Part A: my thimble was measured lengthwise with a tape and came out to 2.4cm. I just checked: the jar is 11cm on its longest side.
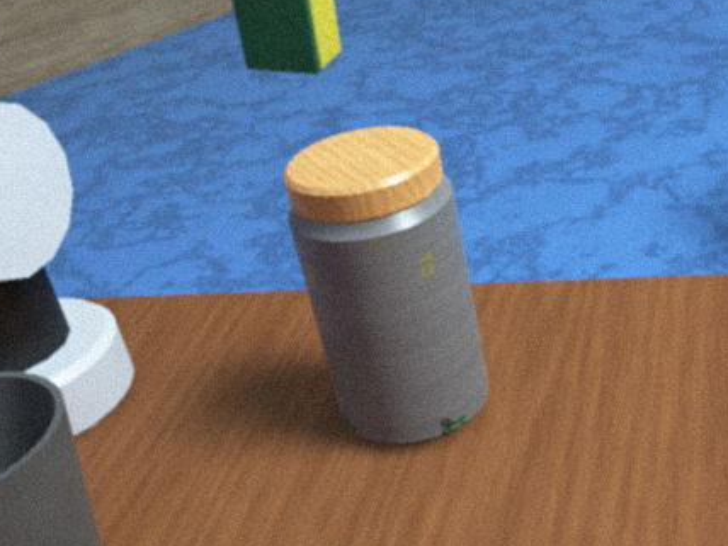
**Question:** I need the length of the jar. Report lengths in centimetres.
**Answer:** 11cm.

